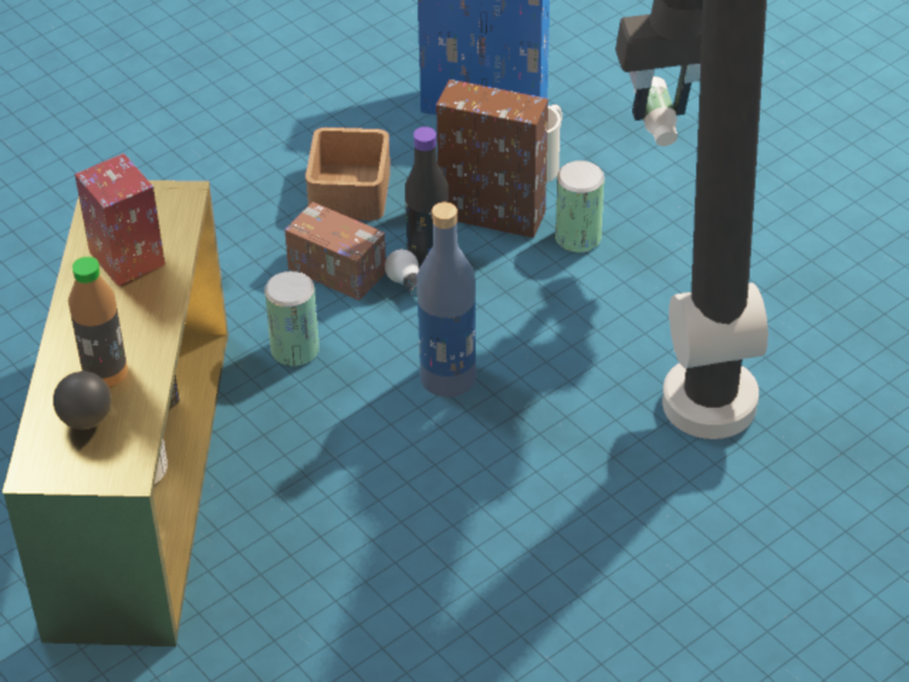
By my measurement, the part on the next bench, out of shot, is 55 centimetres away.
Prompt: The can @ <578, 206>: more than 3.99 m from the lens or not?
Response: no

